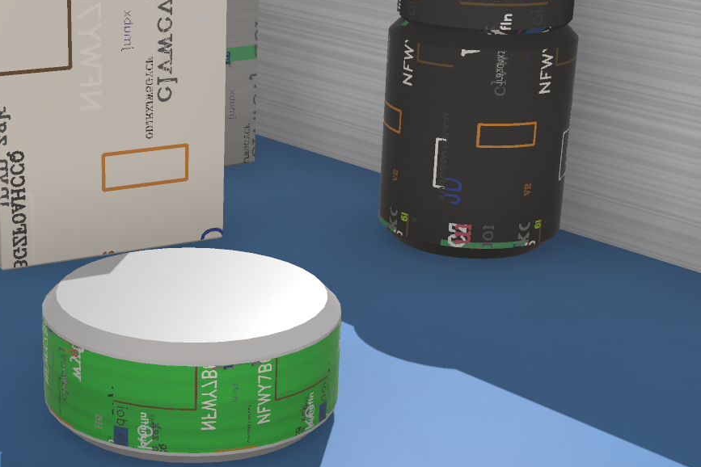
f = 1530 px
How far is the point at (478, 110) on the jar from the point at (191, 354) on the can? roughly 19.7 cm
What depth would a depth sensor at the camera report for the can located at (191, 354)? Roughly 39.7 cm.
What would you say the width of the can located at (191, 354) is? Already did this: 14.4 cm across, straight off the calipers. Using the given value, 14.4 cm.
